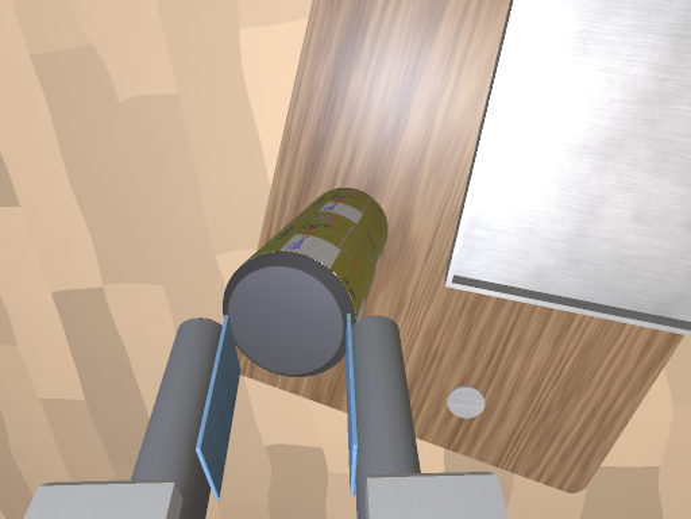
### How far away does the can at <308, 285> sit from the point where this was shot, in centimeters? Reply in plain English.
16.8 cm from the camera.

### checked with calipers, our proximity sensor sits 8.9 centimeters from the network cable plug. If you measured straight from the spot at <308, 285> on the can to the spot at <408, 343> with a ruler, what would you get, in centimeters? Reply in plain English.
Somewhere around 16.8 cm.

